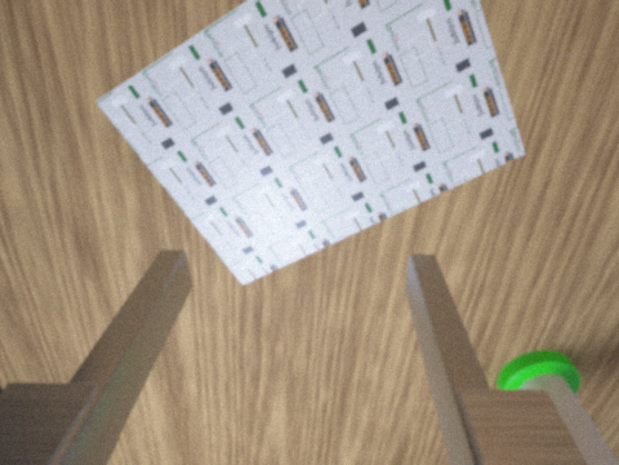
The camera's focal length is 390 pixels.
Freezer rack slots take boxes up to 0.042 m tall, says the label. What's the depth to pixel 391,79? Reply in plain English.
I'd estimate 0.304 m.
